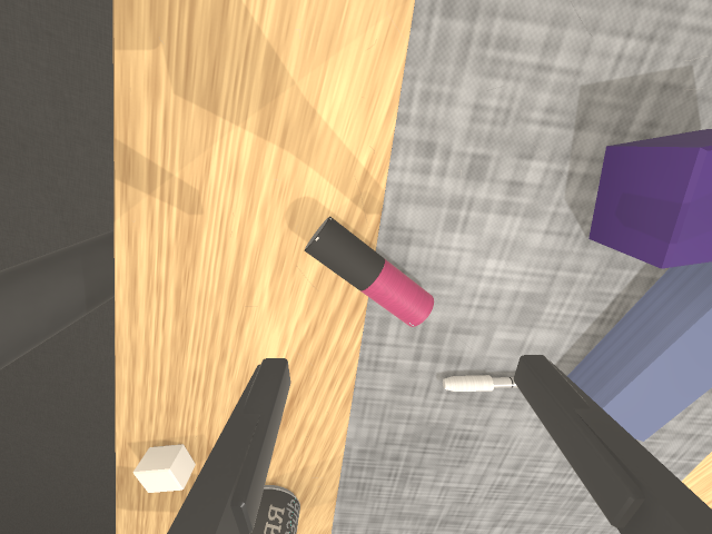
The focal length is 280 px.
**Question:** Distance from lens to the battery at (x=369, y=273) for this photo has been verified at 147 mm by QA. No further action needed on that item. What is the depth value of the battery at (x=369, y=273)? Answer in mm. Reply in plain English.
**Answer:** The camera is 147 mm from the battery at (x=369, y=273).

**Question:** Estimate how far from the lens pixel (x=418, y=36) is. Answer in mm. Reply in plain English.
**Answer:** It's 124 mm away.

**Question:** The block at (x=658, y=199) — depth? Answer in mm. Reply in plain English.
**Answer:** That's 121 mm.

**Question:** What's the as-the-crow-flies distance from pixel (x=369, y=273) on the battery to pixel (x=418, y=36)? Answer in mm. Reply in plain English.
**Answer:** Straight line: 111 mm.

